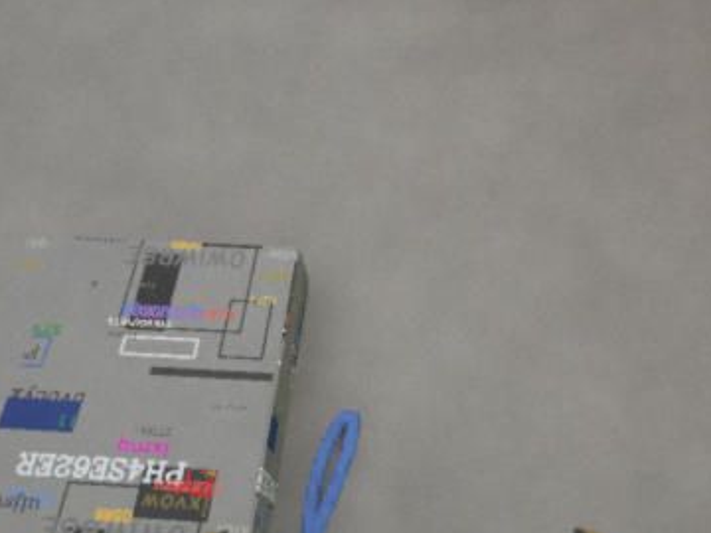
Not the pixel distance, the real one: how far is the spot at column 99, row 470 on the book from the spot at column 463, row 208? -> 0.226 m.
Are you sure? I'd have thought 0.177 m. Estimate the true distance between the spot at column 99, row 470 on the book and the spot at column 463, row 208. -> 0.226 m.
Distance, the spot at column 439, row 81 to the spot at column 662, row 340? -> 0.215 m.
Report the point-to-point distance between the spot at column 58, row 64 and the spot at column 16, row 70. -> 0.027 m.
